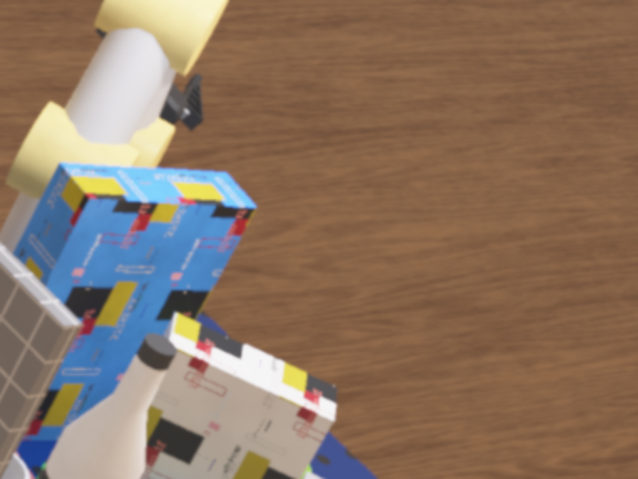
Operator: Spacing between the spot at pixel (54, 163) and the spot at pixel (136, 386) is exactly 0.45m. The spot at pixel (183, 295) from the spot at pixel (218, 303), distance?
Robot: Around 1.93m
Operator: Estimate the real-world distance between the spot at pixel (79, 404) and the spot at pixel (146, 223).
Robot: Around 0.22m
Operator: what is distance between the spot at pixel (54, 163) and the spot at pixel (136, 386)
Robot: 0.45m
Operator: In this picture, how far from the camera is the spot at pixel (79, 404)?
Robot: Around 3.56m
